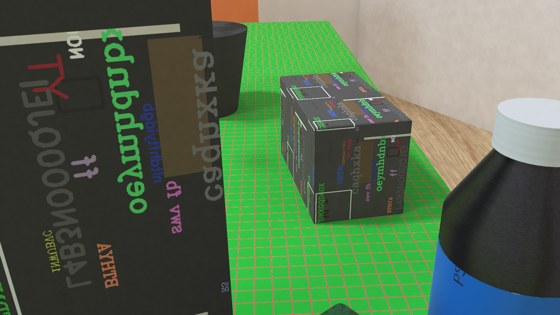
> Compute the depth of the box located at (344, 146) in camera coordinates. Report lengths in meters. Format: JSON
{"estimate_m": 0.334}
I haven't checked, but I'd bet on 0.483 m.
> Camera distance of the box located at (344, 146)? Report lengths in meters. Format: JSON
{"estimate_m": 0.334}
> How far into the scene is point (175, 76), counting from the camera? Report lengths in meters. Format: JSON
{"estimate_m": 0.166}
